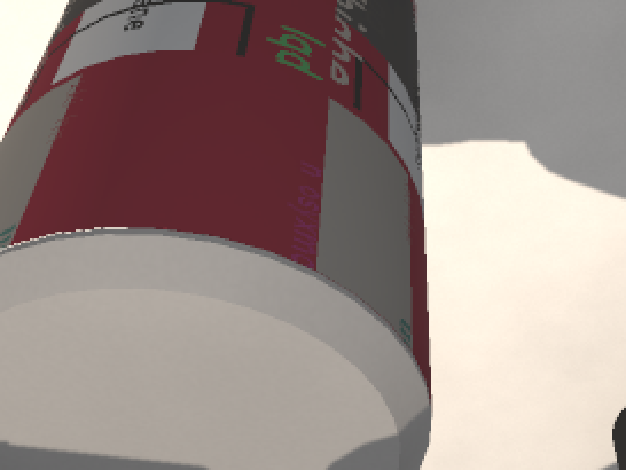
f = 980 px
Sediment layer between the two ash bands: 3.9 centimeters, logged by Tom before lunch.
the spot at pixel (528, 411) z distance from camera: 30.9 centimeters
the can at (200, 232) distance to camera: 10.5 centimeters
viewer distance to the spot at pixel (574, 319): 27.9 centimeters
